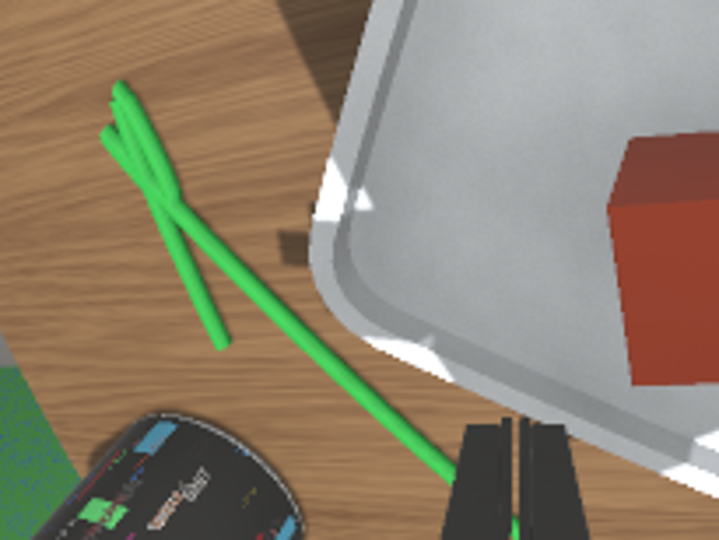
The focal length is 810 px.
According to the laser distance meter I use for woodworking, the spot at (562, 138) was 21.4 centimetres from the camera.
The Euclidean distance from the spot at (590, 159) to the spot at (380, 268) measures 7.8 centimetres.
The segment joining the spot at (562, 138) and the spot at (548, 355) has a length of 7.3 centimetres.
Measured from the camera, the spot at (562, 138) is 21.4 centimetres away.
